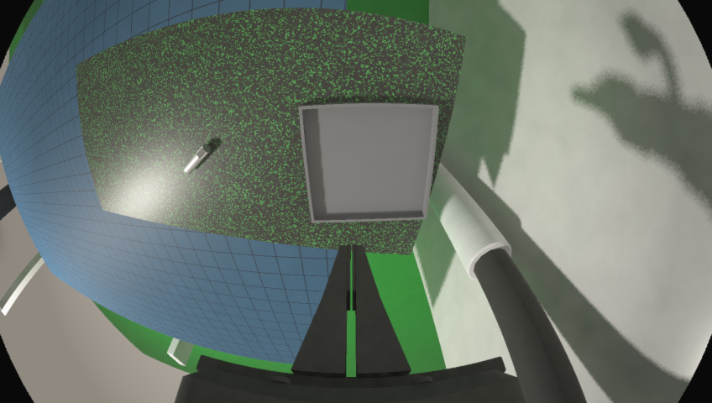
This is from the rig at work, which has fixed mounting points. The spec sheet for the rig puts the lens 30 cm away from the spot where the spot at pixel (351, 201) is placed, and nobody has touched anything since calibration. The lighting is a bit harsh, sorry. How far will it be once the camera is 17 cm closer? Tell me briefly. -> That would be 13 cm.
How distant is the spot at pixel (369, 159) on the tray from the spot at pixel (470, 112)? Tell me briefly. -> Straight line: 41.3 cm.
